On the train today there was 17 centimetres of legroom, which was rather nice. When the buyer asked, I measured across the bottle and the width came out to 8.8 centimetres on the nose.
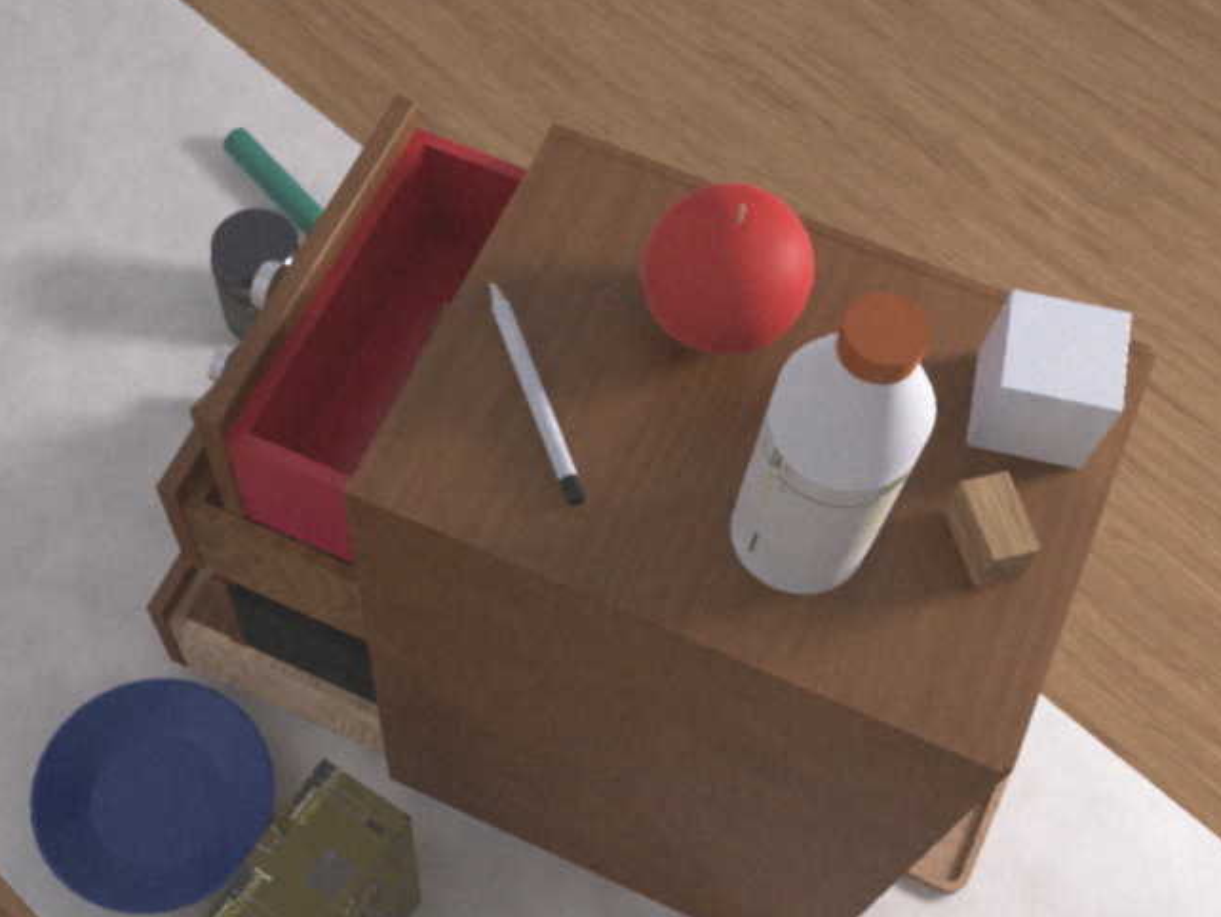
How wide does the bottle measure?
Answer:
The width of the bottle is 8.8 centimetres.
